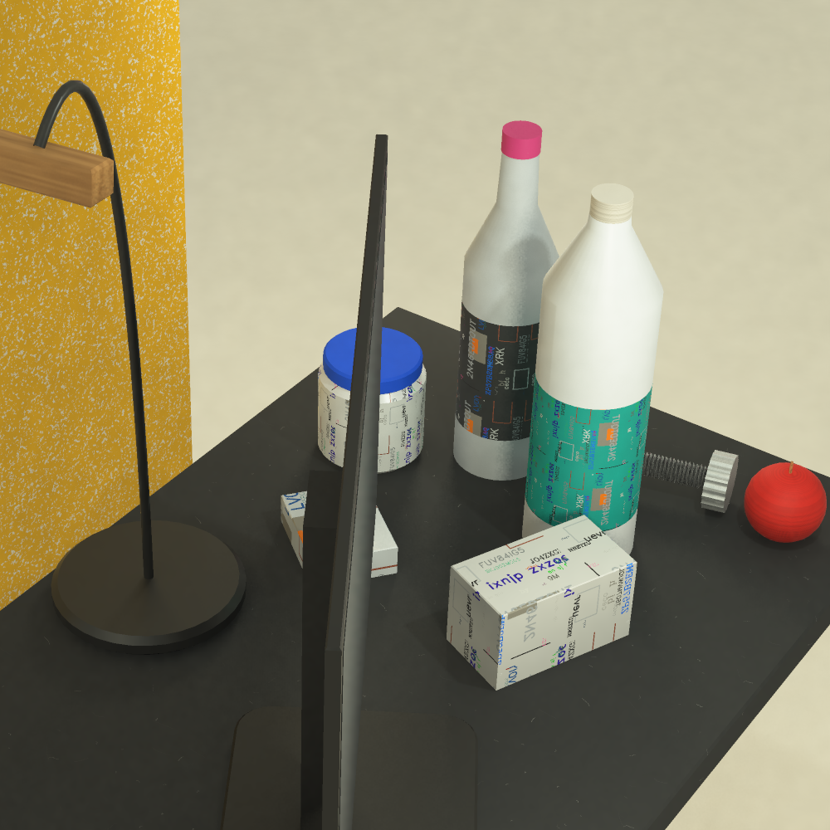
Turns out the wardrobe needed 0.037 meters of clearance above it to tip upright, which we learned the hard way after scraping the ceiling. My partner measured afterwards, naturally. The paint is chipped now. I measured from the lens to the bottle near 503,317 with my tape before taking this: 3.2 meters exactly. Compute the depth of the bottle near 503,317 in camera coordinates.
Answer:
3.2 meters
